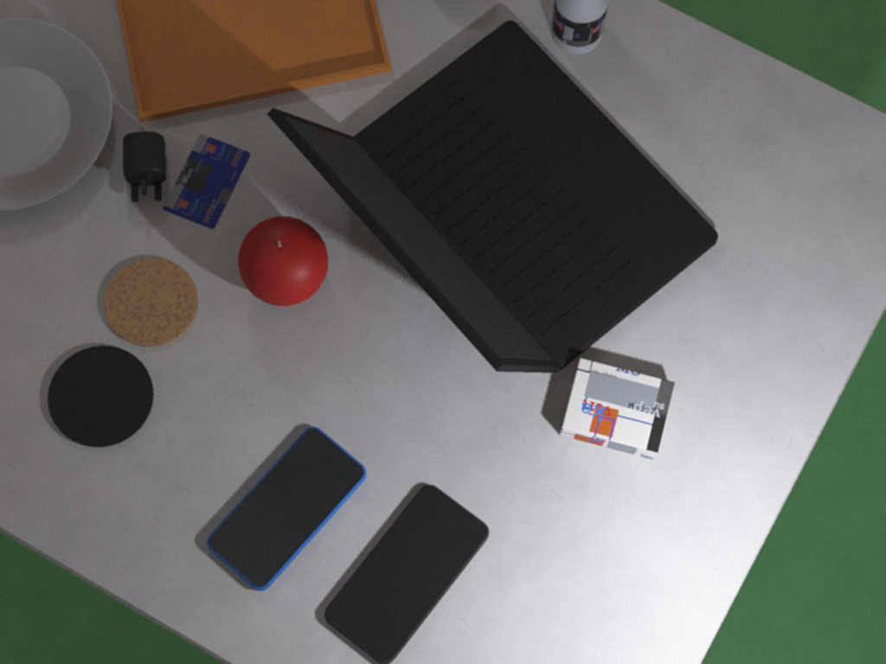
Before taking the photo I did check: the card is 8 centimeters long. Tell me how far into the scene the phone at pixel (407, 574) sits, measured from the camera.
The depth is 150 centimeters.
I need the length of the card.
You said it's 8 centimeters.
